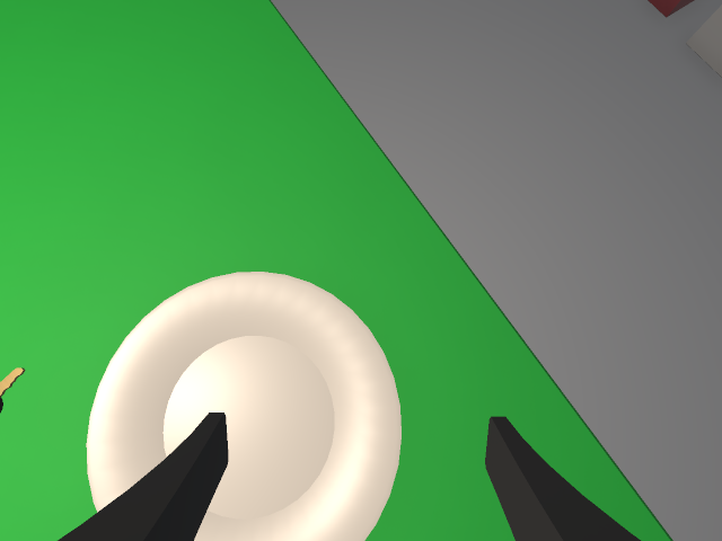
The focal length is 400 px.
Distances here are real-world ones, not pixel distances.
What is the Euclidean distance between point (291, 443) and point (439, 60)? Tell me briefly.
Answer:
Roughly 48.4 inches in a straight line.
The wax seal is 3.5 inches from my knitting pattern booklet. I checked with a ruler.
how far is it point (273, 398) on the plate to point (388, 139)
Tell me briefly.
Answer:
About 39.4 inches, straight-line.
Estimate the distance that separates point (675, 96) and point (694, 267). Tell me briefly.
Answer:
Somewhere around 19.9 inches.
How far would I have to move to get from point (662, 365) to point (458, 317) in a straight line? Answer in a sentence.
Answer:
They're about 38.3 inches apart.
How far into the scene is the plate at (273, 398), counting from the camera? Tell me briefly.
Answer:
10.5 inches, roughly.
